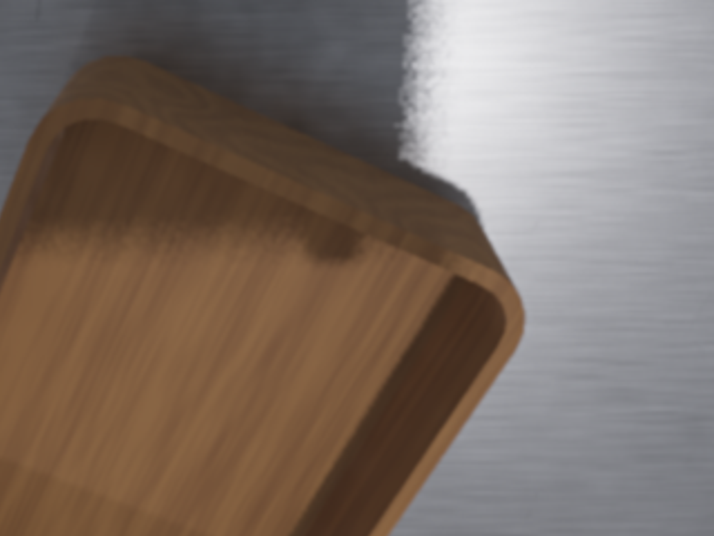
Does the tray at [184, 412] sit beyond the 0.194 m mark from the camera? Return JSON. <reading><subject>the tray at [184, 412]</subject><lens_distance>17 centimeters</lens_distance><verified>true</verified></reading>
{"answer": false}
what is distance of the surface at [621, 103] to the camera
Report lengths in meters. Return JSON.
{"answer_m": 0.156}
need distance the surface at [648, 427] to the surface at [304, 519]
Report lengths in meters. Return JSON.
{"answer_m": 0.066}
